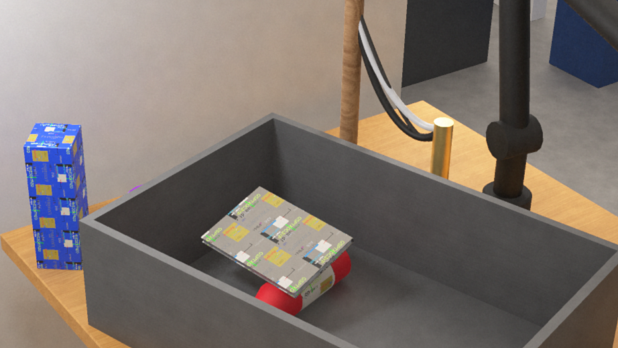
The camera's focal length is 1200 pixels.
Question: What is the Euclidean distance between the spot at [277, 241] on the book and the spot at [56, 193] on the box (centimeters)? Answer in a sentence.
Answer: They're about 32 cm apart.

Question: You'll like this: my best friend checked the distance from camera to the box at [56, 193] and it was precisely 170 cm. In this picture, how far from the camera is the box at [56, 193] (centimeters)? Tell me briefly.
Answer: 170 cm from the camera.

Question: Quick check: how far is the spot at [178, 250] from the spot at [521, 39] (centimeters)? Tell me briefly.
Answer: 60 cm

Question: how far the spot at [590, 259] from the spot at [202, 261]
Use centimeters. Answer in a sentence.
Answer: It comes to 57 cm.

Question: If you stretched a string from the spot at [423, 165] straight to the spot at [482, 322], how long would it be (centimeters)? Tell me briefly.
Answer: 45 cm

